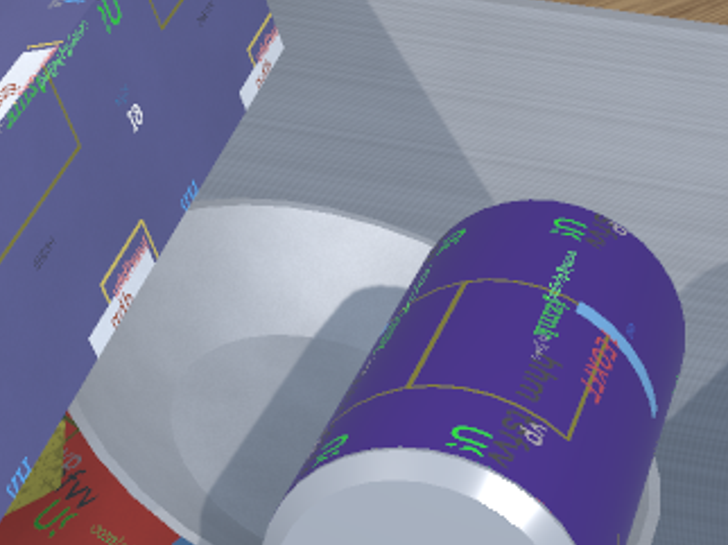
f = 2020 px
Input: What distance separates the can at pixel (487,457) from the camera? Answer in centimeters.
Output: About 36.7 centimetres
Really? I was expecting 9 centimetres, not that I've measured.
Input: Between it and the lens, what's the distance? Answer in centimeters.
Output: About 36.7 centimetres
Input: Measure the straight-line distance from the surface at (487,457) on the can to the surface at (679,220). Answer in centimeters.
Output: About 20.9 centimetres
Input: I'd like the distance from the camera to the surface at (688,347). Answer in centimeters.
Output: About 58 centimetres
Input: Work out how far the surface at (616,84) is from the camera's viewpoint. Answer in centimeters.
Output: About 54.3 centimetres
